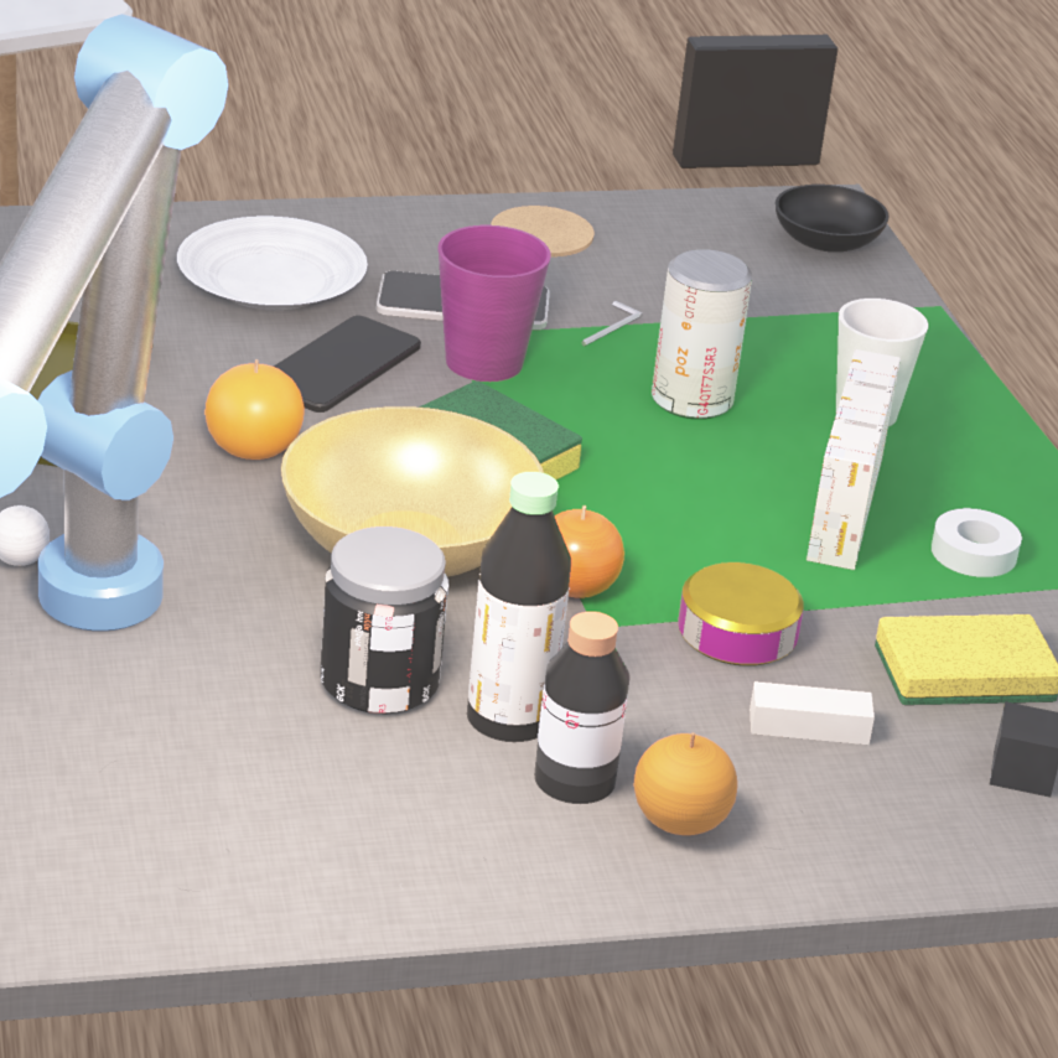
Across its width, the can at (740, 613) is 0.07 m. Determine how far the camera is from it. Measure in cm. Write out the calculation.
Actual size = 7.0 cm (given)
Edge pixels: (680, 605), (800, 622)
Size in the image = √((800 − 680)² + (622 − 605)²) = 121 px
Focal length ≈ 2720 px
Depth = focal length × actual size / size in the image = 2720 × 7.0 / 121 = 157.4 cm
